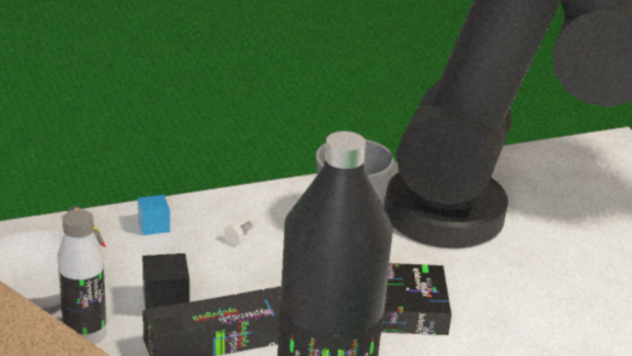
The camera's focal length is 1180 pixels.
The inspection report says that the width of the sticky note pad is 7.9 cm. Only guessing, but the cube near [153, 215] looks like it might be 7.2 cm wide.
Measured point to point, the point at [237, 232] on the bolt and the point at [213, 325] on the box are 19.7 cm apart.
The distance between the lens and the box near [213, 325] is 115.9 cm.
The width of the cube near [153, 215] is 3.6 cm.
